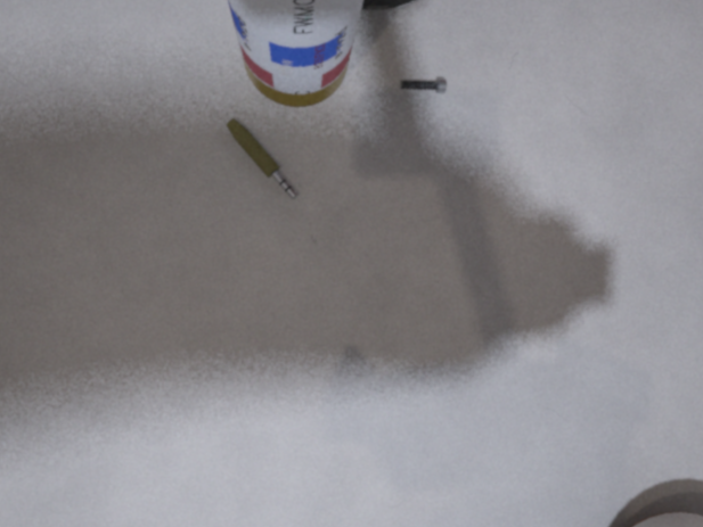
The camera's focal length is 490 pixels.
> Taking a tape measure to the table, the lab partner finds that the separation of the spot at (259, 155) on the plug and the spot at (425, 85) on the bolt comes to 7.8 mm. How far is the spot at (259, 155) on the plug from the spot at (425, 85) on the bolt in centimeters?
I think there's been a mix-up: it looks like 7.8 centimetres, not 7.8 mm.
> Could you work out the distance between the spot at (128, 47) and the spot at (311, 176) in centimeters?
9.3 centimetres
